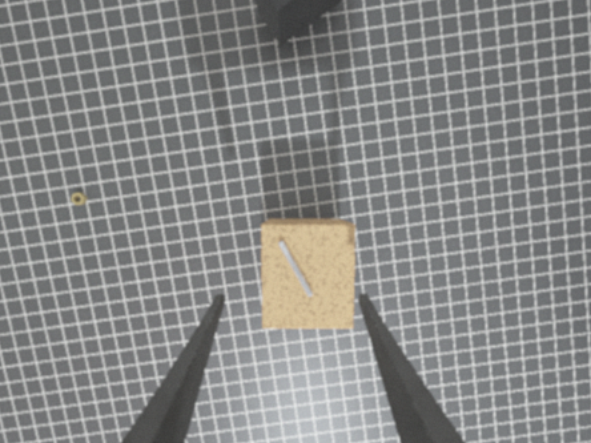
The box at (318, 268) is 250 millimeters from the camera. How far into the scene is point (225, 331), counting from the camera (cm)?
It's 34 cm away.
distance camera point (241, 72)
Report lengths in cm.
The camera is 31.8 cm from point (241, 72).
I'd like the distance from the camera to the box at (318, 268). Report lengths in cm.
Depth: 25 cm.
